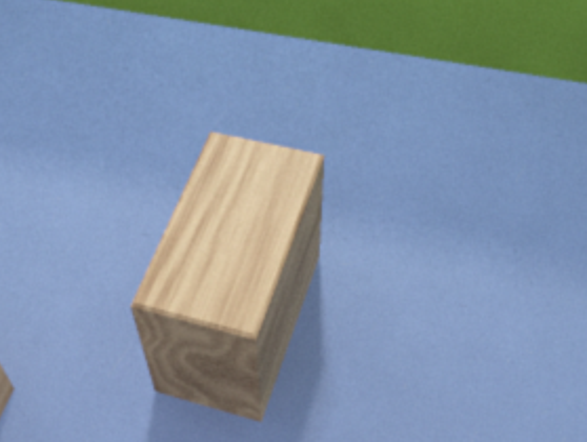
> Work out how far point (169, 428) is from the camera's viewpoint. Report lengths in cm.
38.9 cm, roughly.
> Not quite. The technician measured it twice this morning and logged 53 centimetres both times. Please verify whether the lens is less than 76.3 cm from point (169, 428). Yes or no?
yes
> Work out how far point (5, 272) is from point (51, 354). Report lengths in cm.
It comes to 7.7 cm.
